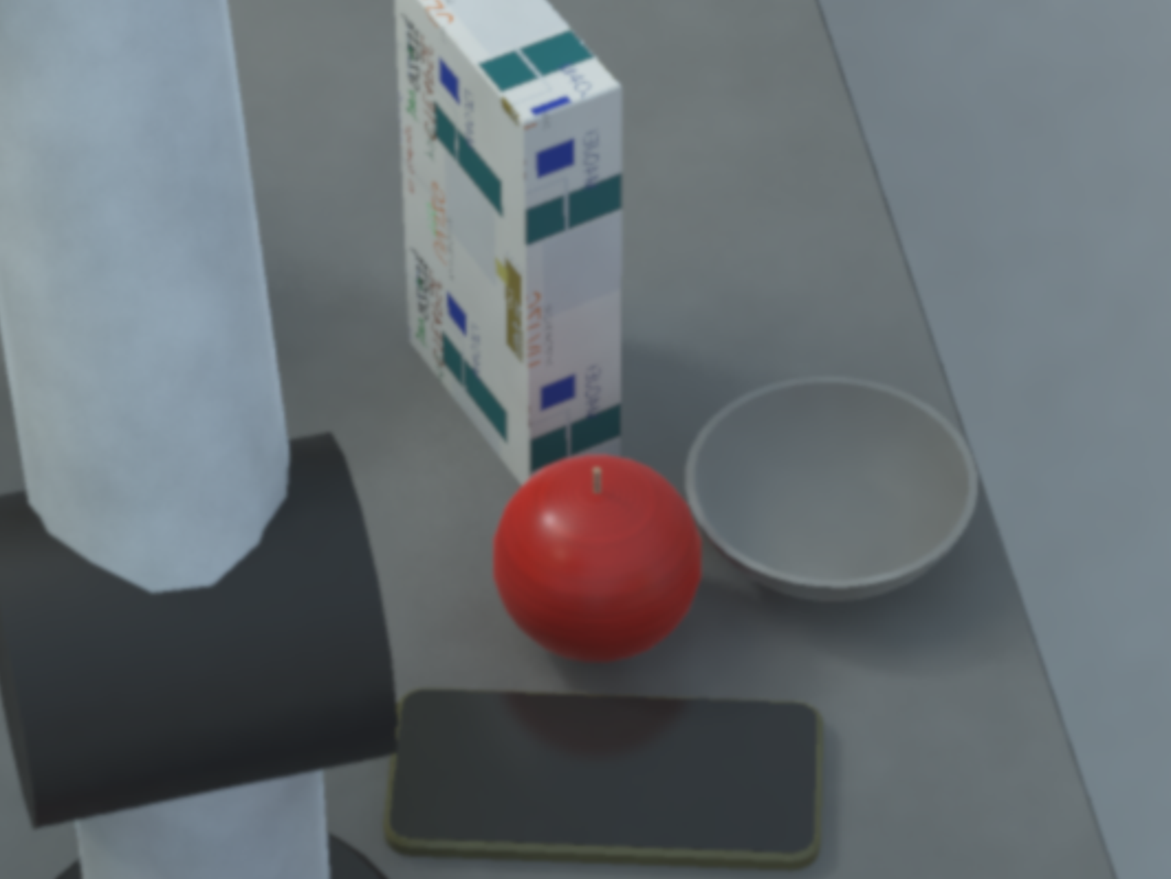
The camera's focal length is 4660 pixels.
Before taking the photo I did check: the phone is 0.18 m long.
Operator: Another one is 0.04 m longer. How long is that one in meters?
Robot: 0.22
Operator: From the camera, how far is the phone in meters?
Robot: 1.96
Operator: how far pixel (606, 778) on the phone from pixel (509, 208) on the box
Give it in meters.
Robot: 0.24
